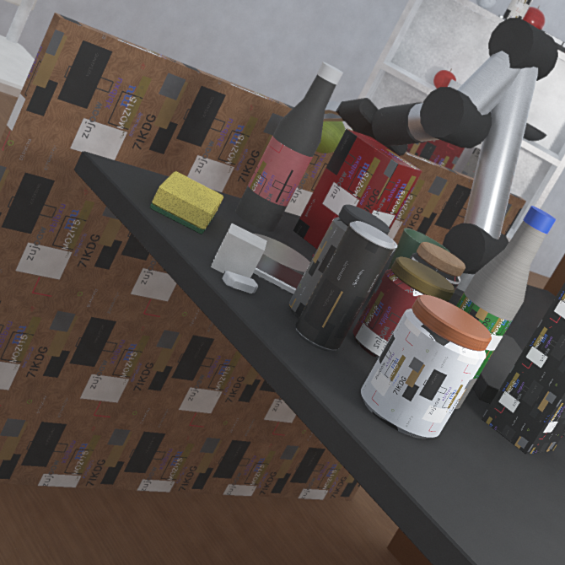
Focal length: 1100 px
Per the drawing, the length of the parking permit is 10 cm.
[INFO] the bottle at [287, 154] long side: 23.1 cm.
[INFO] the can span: 13.9 cm.
